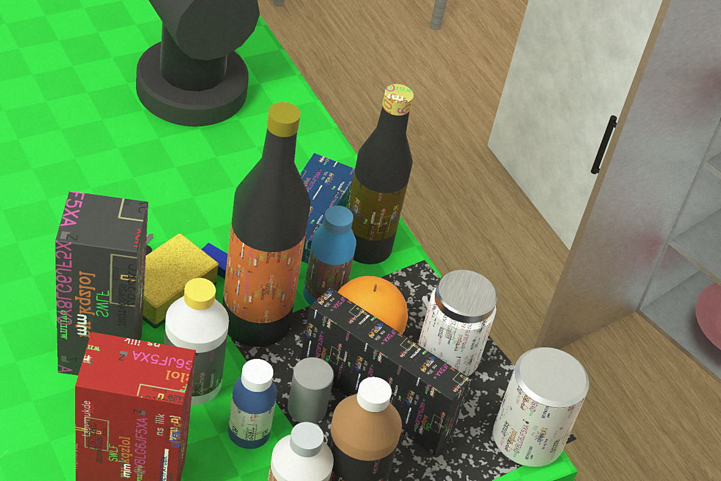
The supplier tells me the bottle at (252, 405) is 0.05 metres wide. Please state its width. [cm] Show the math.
Physical size = 5.0 cm (as stated)
So the width is 5.0 cm.
